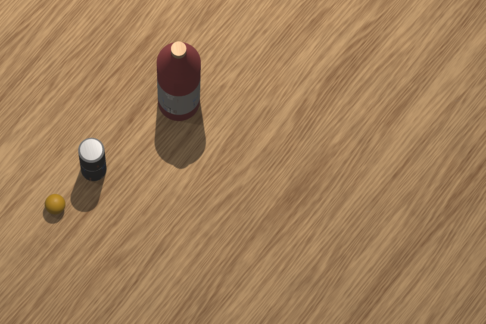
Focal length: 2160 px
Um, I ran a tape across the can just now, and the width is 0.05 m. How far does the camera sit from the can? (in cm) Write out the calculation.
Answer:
Physical size ≈ 5.0 cm, as given
Opposite edges: (80, 161), (105, 157)
Apparent size = √((105 - 80)² + (161 - 157)²) = 25 px
Distance = focal length · physical size / apparent size = 2160 · 5.0 / 25 = 432.0 cm
